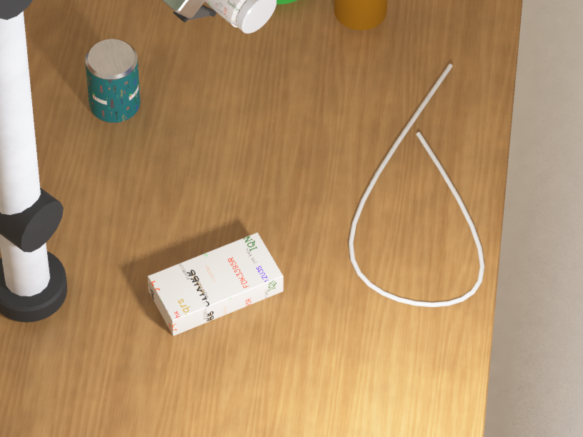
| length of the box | 17 cm. |
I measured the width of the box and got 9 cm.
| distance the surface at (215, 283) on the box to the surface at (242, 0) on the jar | 39 cm. |
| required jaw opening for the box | 9 cm. |
